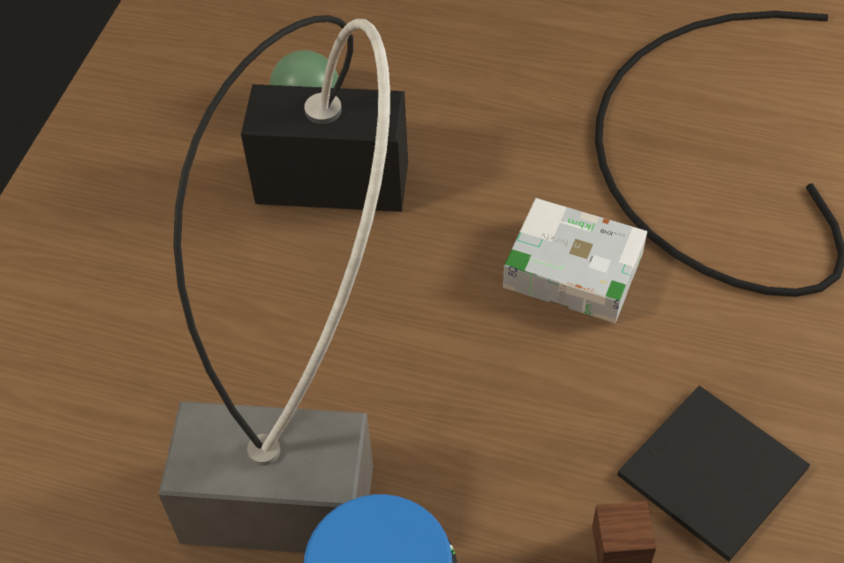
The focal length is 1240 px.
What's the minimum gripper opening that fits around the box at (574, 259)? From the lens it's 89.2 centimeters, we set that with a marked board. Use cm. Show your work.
Depth = 89.2 cm (your figure)
Edge pixels: (515, 240), (632, 277)
Size in pixels = √((632 − 515)² + (277 − 240)²) = 123 px
Actual size = depth × size in pixels ÷ focal length = 89.2 × 123 ÷ 1240 = 8.8 cm
